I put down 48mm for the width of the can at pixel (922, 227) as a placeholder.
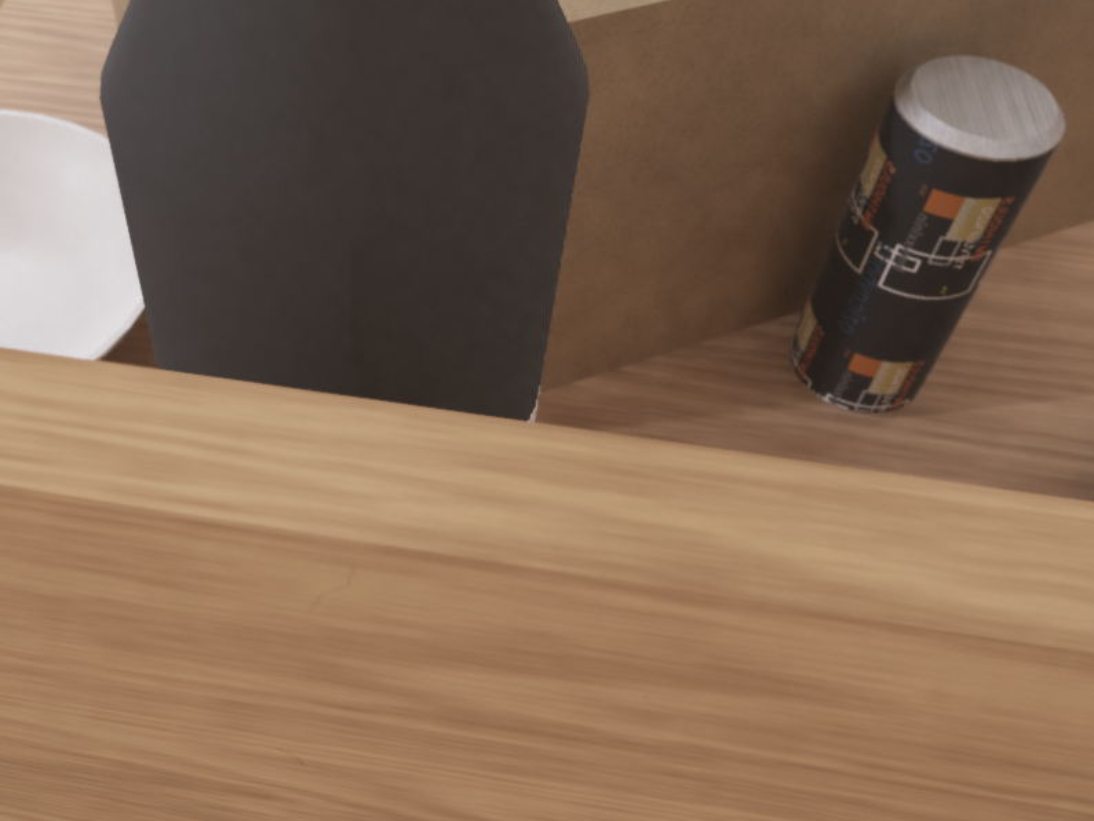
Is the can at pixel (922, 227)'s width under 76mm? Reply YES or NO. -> YES
